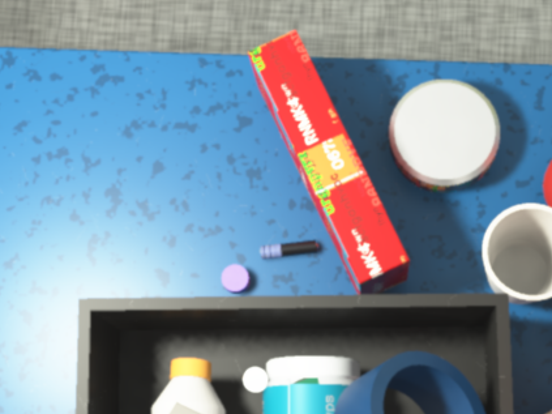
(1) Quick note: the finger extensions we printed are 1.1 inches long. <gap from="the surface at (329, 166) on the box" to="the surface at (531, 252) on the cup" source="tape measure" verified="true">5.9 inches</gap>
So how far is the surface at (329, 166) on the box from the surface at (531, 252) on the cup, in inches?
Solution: 5.9 inches
